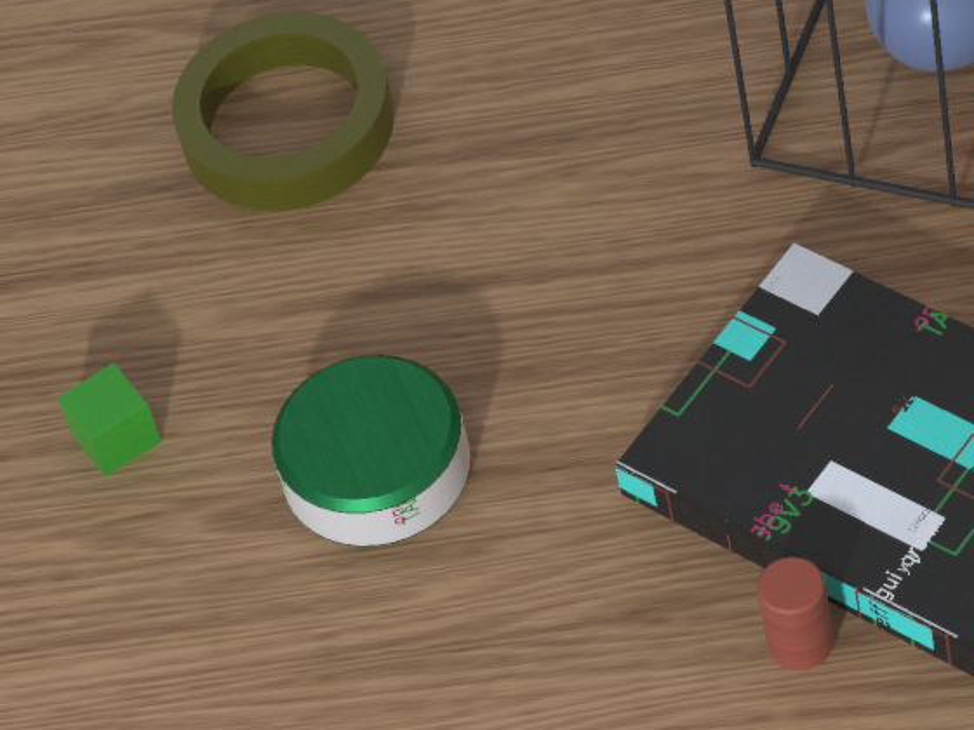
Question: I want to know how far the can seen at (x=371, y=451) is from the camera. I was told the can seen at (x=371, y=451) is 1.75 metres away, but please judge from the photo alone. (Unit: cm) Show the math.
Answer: Physical size ≈ 8.4 cm
Edges: (281, 481), (462, 420)
Size in pixels = √((462 - 281)² + (481 - 420)²) = 191 px
Focal length ≈ 4300 px
Distance = focal length · physical size / size in pixels = 4300 · 8.4 / 191 = 189.1 cm
